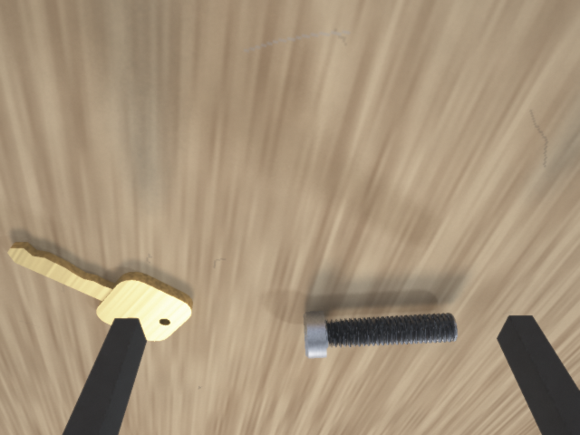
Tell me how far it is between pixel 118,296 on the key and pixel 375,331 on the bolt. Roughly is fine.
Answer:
0.09 m
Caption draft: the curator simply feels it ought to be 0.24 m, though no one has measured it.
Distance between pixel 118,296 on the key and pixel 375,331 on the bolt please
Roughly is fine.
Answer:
0.09 m
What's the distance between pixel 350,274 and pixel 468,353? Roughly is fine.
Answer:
0.07 m
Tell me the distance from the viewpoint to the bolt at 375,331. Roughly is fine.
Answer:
0.14 m
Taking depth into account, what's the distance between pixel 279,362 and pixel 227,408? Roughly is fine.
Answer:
0.04 m
